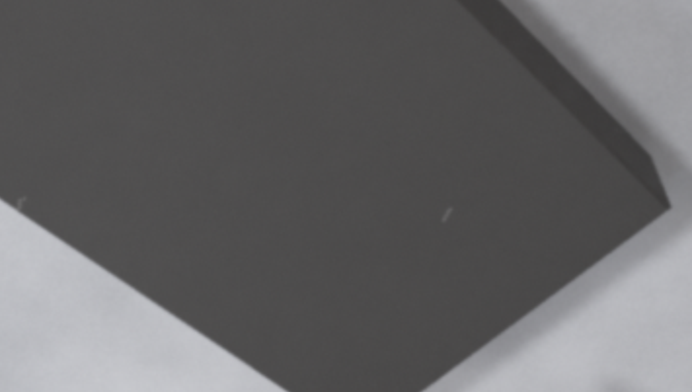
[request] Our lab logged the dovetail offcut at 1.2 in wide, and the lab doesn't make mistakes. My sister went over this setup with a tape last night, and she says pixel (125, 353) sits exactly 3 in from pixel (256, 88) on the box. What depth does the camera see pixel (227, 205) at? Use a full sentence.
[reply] The depth of pixel (227, 205) is 5 in.
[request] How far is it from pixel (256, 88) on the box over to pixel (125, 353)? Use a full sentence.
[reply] The direct distance between pixel (256, 88) on the box and pixel (125, 353) works out to 3 in.
